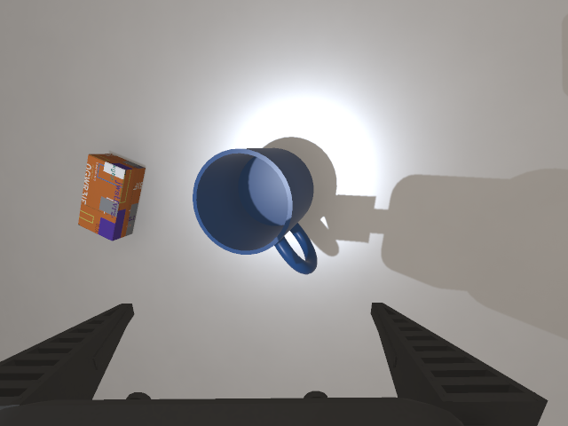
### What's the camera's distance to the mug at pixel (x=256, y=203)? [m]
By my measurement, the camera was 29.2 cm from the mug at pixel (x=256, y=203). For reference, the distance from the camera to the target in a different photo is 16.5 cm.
0.292 meters

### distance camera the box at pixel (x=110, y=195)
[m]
0.304 meters

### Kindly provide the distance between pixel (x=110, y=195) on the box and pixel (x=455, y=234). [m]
0.312 meters

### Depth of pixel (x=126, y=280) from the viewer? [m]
0.358 meters

